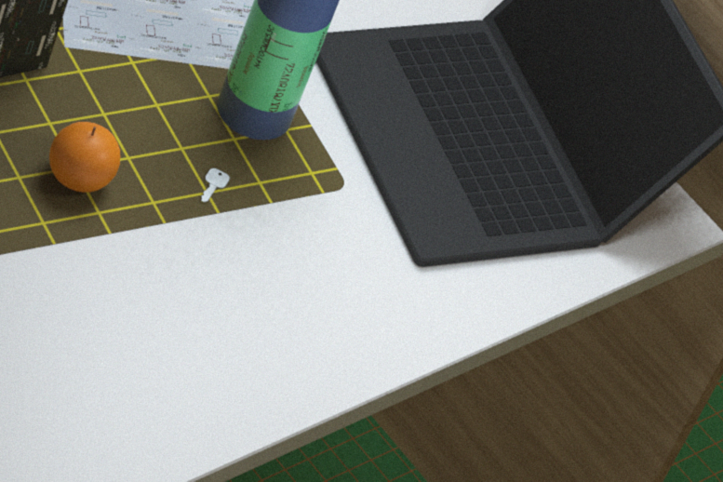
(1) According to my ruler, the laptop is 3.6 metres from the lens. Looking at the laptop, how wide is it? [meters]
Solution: Approx. 0.35 m.
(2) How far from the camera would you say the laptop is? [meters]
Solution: 3.6 m.
